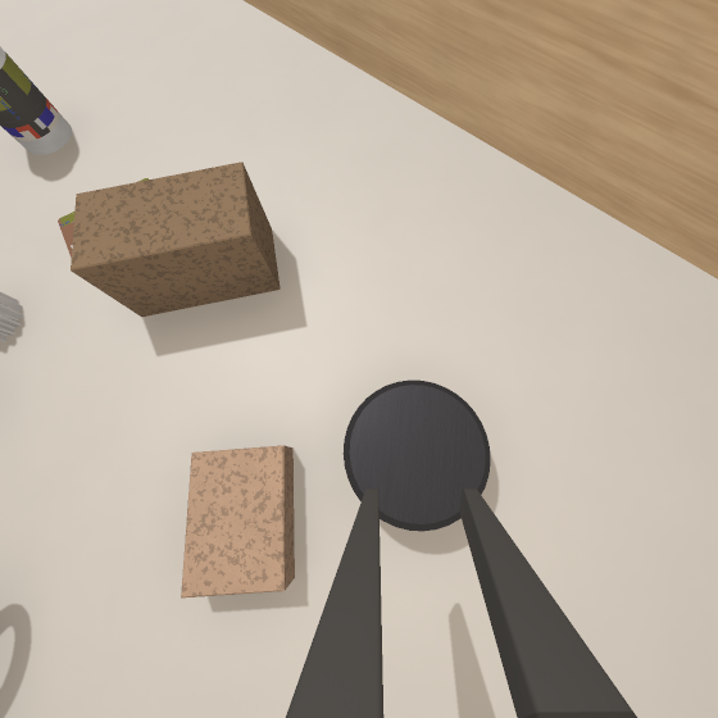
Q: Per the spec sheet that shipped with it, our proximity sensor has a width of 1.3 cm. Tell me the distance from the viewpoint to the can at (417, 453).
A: 19.9 cm from the camera.
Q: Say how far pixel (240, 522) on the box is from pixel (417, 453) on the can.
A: About 10.9 cm, straight-line.
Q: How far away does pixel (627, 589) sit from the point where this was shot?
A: Around 20.4 cm.
